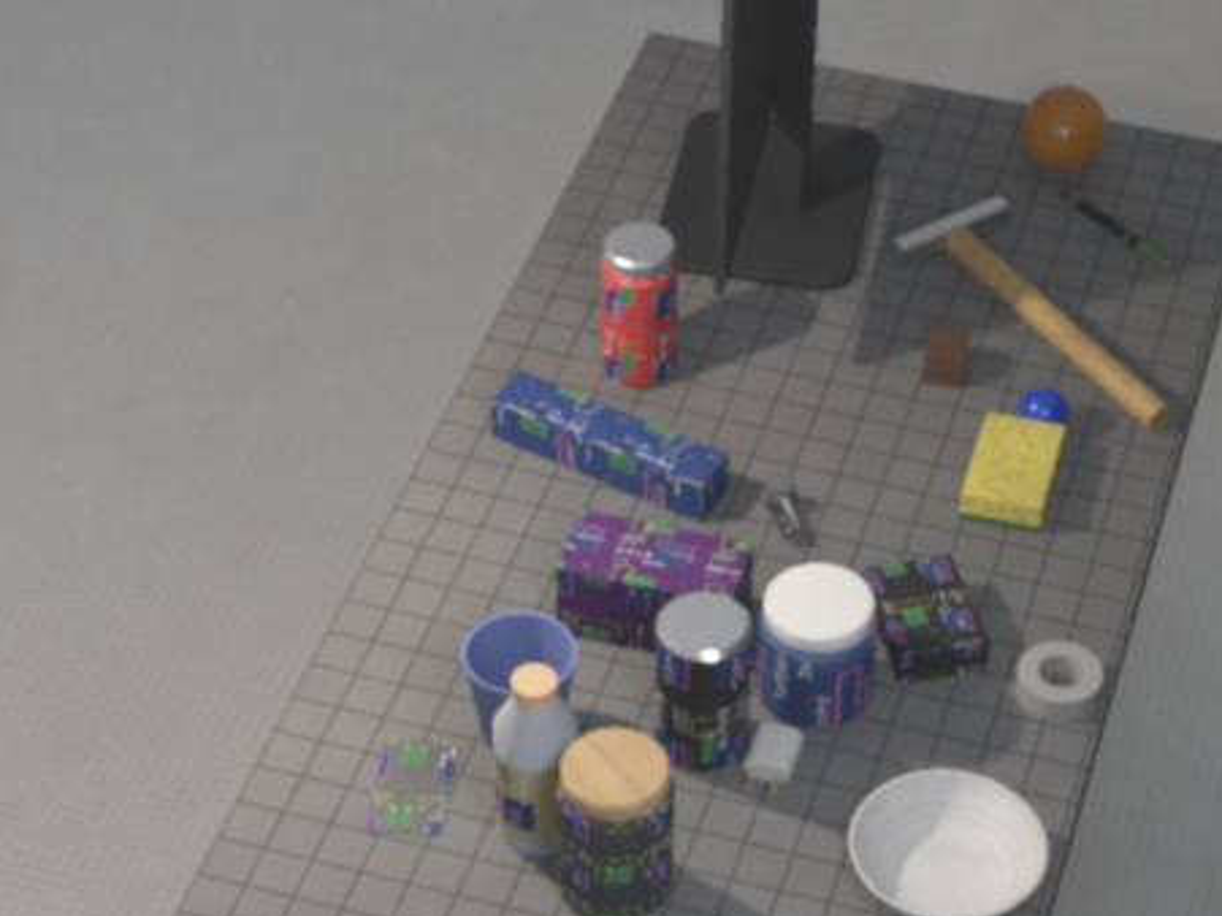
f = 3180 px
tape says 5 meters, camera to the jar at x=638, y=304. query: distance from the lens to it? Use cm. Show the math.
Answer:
Depth = 500.0 cm (as stated)
There's nothing to calculate: the depth is 500.0 cm.
